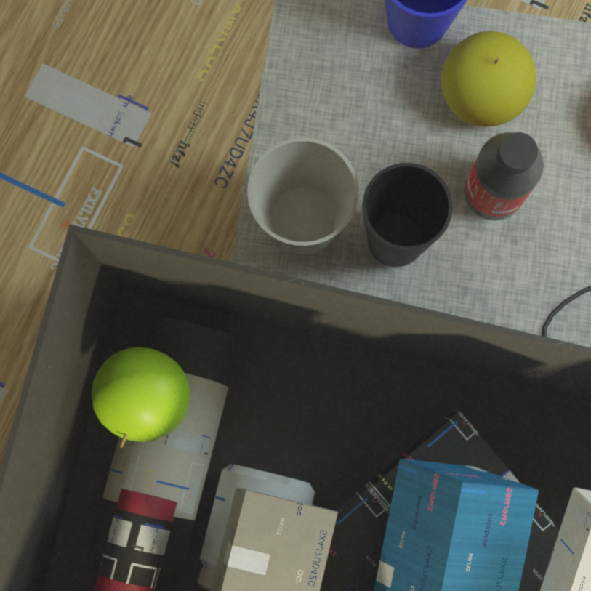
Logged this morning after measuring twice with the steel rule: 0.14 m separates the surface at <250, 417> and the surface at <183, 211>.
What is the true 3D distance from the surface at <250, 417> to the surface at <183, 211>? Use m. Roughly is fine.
0.14 m

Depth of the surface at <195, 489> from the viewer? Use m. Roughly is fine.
0.66 m

